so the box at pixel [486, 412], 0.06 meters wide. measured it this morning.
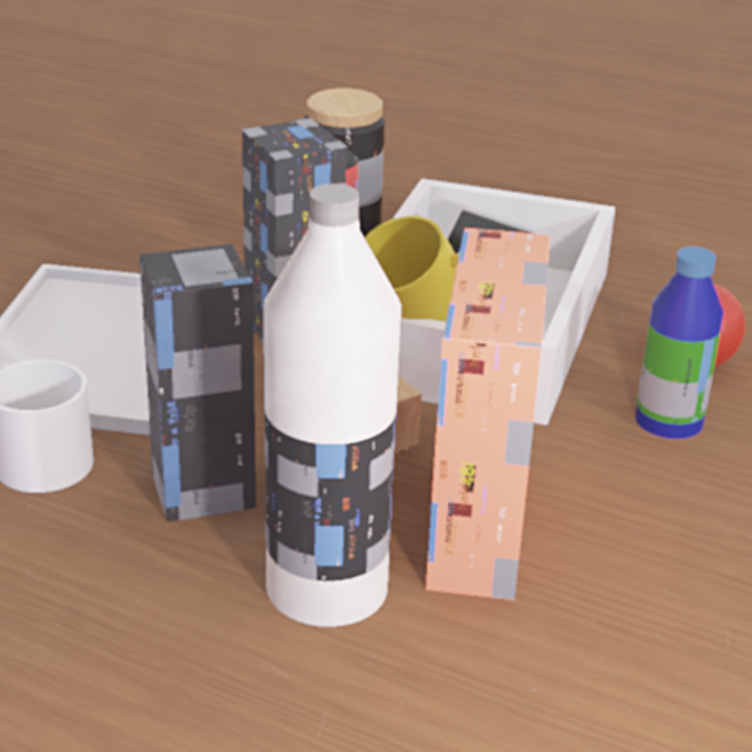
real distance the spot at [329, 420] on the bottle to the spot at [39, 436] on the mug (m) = 0.28
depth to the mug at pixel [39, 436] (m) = 1.05
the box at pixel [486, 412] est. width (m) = 0.06
